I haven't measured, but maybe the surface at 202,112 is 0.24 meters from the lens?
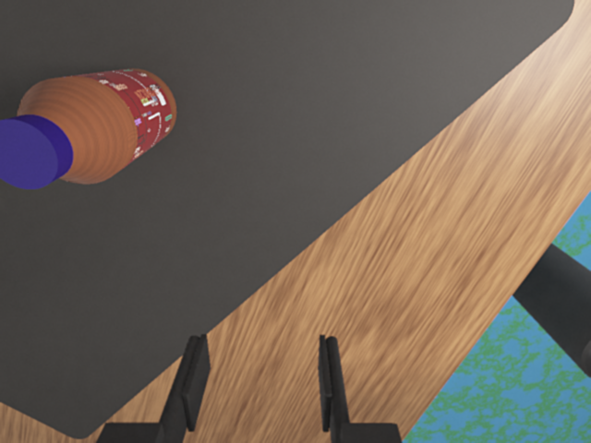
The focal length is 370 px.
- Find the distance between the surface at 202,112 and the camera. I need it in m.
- 0.289 meters
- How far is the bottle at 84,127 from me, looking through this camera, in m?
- 0.175 meters
